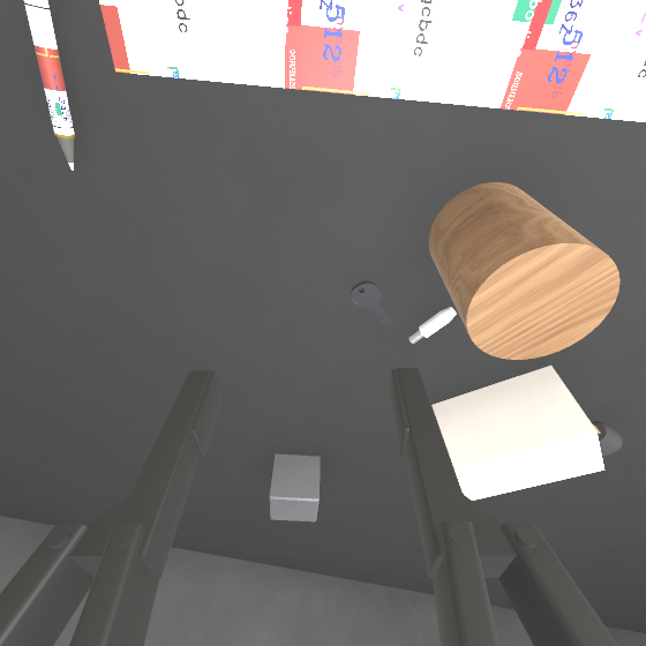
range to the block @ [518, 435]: 24 cm
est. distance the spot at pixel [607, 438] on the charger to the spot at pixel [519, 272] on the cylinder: 25 cm
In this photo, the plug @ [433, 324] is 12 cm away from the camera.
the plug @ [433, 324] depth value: 12 cm
